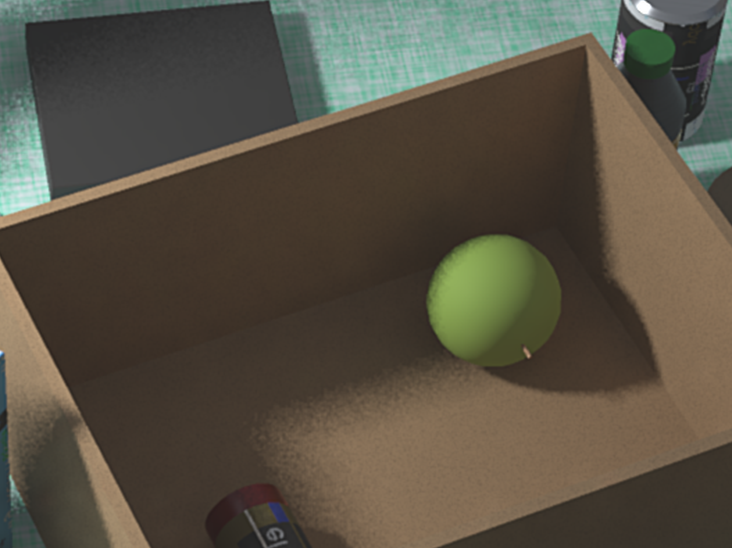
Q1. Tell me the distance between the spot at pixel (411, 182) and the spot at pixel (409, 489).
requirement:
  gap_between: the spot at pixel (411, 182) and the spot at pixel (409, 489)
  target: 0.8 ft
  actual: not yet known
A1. 0.6 ft

